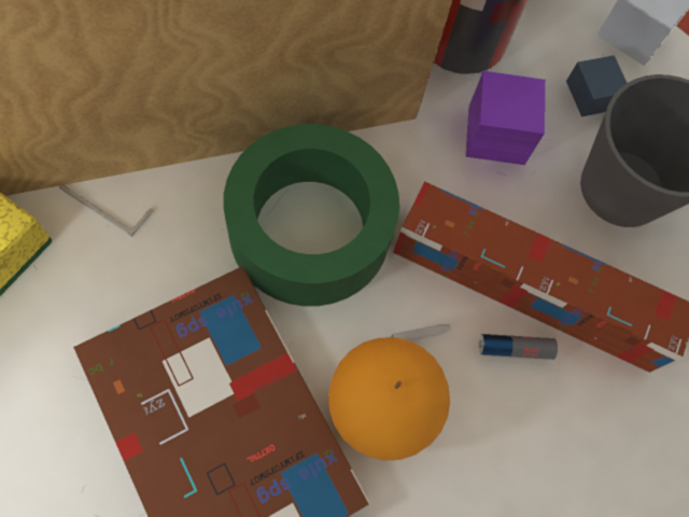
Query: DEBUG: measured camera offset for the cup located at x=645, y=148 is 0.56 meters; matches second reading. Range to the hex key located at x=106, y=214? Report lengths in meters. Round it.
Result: Depth: 0.52 meters.
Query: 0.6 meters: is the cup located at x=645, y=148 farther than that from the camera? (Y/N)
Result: N
